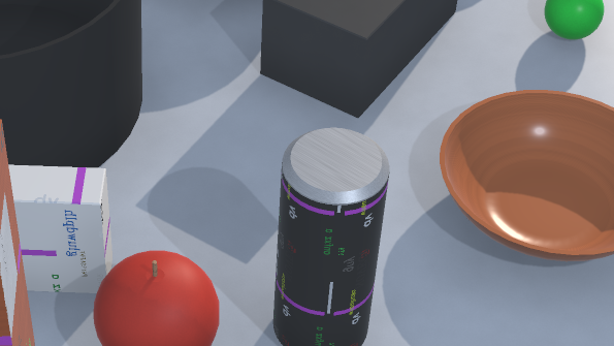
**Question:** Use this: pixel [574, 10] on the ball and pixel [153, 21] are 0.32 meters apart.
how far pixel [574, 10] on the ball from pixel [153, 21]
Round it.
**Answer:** 0.32 meters.

